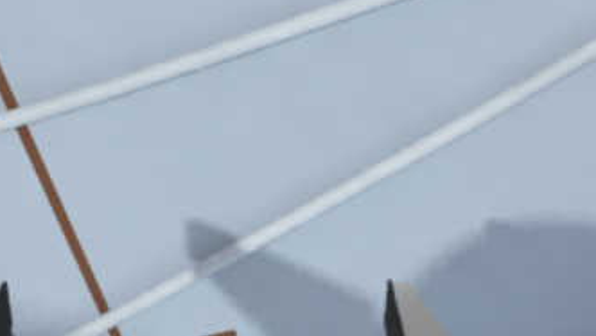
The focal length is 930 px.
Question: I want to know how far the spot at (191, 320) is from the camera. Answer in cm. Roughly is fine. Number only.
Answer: 24

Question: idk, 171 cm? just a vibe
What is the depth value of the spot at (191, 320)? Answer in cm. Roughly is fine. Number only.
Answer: 24

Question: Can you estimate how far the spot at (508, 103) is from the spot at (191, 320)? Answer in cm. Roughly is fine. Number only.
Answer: 10

